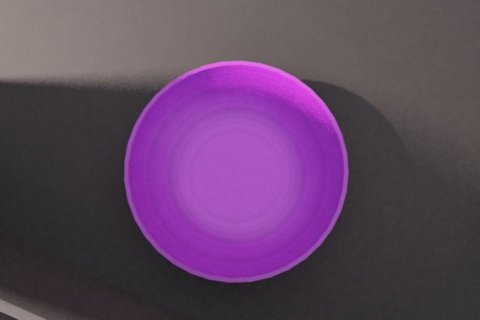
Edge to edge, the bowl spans 161mm.
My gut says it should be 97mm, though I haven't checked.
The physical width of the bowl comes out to 161mm.
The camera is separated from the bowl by 410mm.
